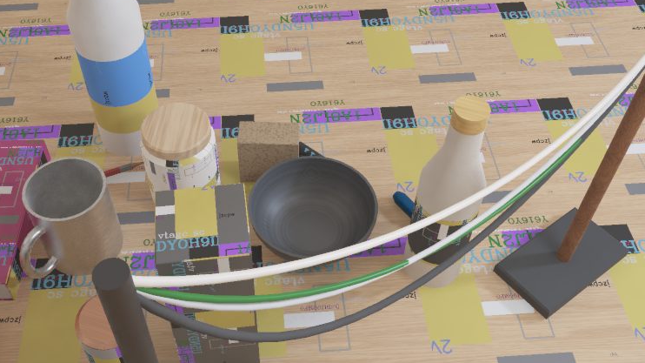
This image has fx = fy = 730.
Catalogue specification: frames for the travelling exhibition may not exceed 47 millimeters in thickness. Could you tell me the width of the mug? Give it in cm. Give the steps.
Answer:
Distance from the camera ~ 72.5 cm
Edge pixels: (31, 218), (116, 213)
Apparent size = sqrt((116 - 31)**2 + (218 - 213)**2) = 85 px
Real size = distance from the camera * apparent size / focal length = 72.5 * 85 / 730 = 8.4 cm
